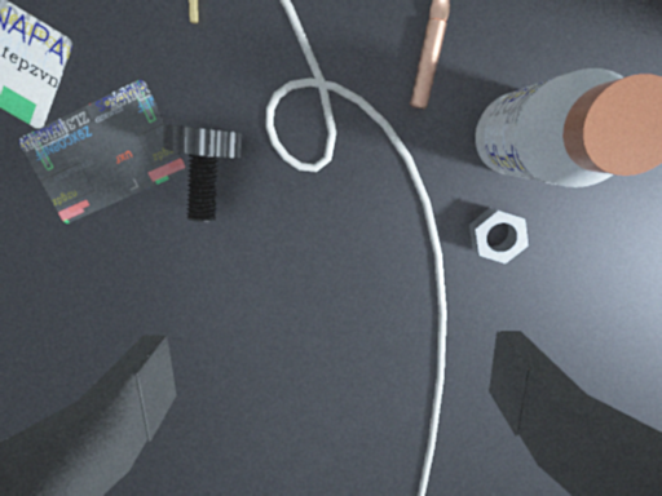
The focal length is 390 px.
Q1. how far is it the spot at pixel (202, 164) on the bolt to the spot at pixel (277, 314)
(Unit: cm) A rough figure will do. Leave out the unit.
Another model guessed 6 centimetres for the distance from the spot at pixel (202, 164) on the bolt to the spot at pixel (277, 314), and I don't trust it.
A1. 10

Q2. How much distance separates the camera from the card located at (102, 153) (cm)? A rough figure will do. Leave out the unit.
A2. 23

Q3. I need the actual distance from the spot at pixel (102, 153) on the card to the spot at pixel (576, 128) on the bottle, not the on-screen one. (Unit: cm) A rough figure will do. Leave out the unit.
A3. 23

